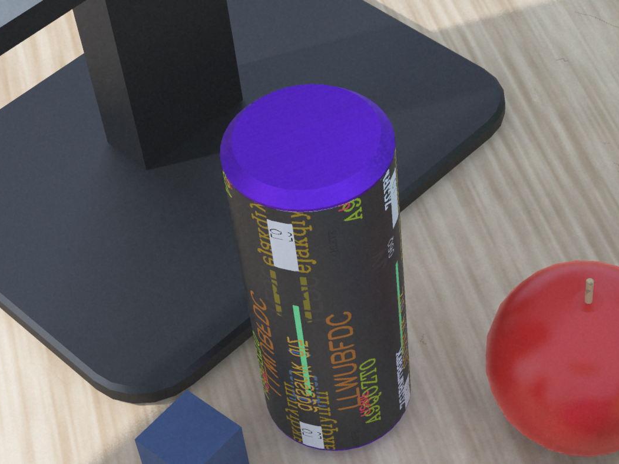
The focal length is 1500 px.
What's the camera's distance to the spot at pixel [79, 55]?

roughly 69cm

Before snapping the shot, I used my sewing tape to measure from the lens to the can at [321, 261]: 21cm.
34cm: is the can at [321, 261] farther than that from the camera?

no

